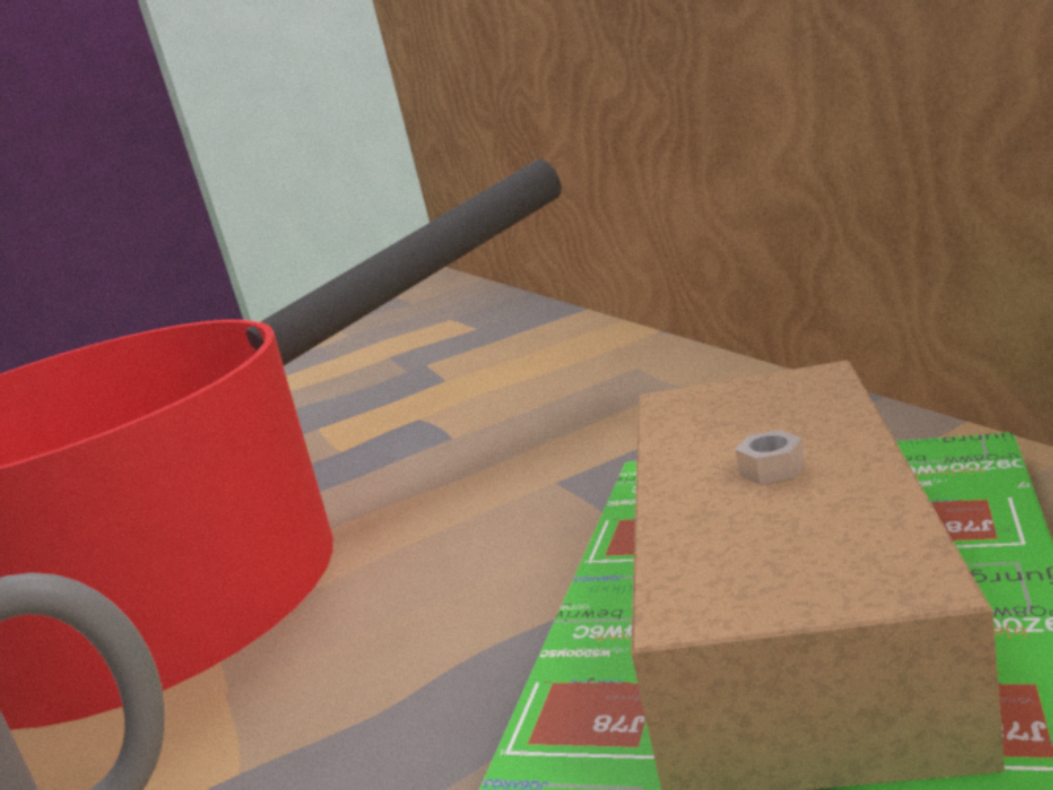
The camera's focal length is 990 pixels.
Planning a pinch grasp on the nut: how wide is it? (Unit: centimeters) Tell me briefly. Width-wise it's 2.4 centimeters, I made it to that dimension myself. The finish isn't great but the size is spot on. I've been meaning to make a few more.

Width-wise, the nut comes in at 2.4 centimeters.

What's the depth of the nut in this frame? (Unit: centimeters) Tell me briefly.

In camera coordinates, the nut has a depth of 35.5 centimeters.

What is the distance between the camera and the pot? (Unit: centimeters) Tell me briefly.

The camera sees the pot at a depth of 44.6 centimeters.

